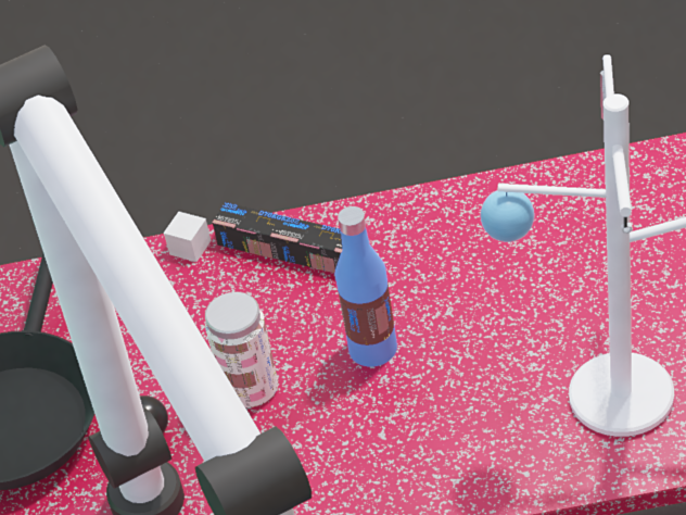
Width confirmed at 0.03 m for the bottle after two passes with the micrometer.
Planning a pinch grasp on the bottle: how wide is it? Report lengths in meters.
0.03 m
